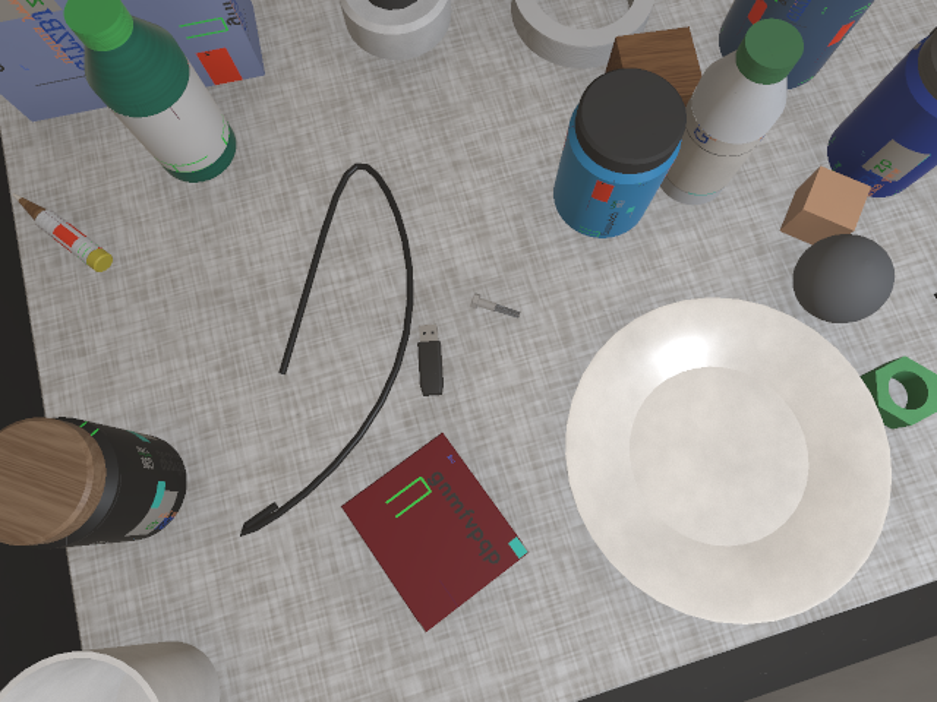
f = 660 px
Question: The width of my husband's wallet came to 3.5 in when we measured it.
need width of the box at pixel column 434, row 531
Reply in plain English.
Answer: Just about 2.9 in.

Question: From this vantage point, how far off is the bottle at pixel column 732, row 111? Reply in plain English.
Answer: Somewhere near 14.5 in.

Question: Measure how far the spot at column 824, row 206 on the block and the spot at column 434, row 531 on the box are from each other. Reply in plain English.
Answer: I get 12.7 in.

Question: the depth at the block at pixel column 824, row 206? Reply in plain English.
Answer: 16.8 in from the camera.

